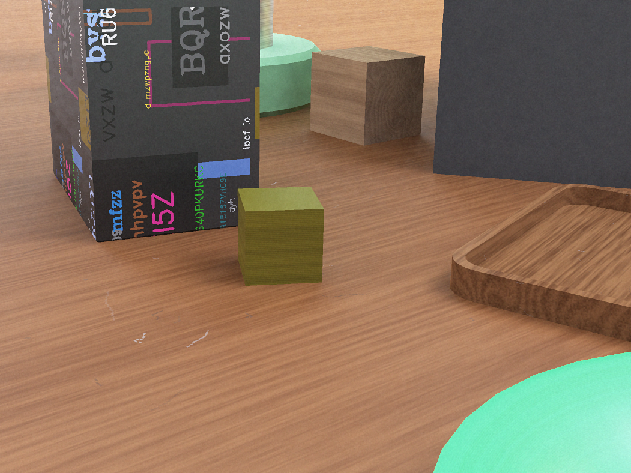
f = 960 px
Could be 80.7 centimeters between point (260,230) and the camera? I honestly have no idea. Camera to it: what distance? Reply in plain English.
About 31.1 centimeters.
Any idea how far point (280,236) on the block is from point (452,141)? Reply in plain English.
I'd say 16 centimeters.
